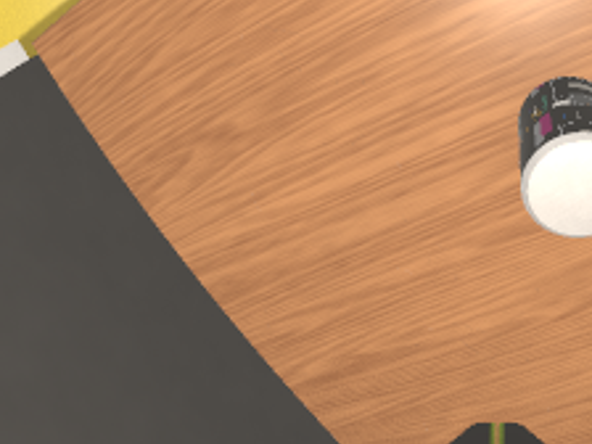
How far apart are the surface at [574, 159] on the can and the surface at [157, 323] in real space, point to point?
543 mm.
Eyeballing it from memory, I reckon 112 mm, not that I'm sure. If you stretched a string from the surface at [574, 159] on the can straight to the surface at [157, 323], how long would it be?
543 mm.
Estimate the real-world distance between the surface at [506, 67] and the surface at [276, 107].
181 mm.
